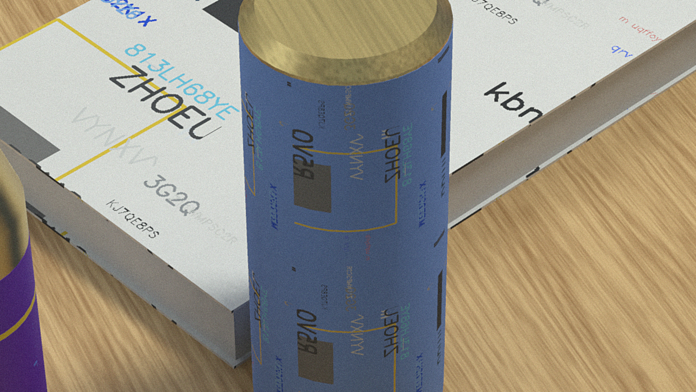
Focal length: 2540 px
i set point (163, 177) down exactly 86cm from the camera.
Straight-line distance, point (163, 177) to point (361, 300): 13.3cm.
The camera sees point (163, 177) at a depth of 86cm.
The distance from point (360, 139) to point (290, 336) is 8.3cm.
